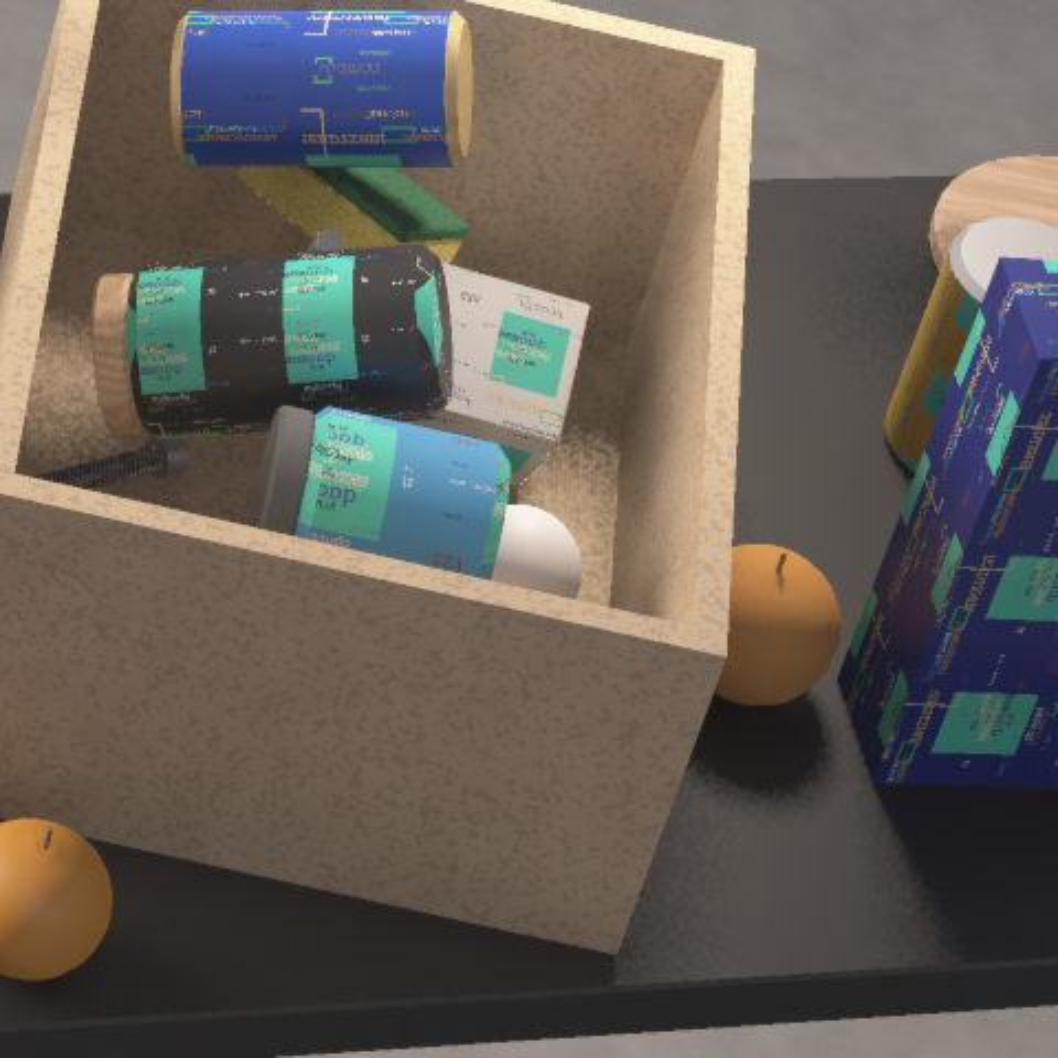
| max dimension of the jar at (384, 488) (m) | 0.1 |
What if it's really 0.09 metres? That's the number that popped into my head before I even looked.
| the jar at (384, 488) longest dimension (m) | 0.1 |
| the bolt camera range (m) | 2.72 |
